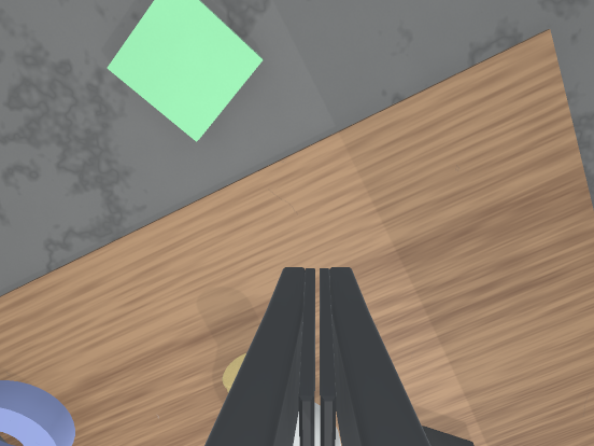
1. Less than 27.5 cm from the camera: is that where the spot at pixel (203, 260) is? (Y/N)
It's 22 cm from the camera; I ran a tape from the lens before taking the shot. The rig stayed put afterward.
Y
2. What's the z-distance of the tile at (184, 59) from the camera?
18.3 cm
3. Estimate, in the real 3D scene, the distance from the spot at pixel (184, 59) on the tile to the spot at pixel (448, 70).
11 cm
